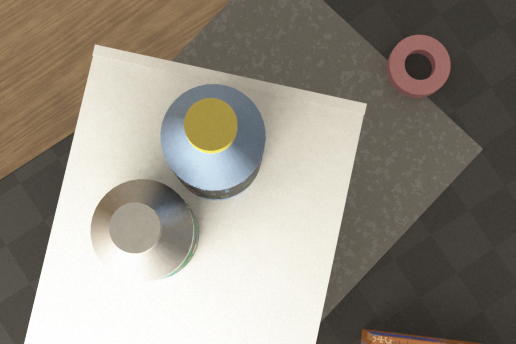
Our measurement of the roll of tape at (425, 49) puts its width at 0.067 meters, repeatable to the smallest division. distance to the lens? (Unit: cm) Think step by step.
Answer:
True size = 6.7 cm (as stated)
Edge pixels: (395, 89), (441, 43)
Size in pixels = √((441 − 395)² + (89 − 43)²) = 65 px
Focal length ≈ 970 px
Distance = focal length × true size ÷ size in pixels = 970 × 6.7 ÷ 65 = 100.0 cm
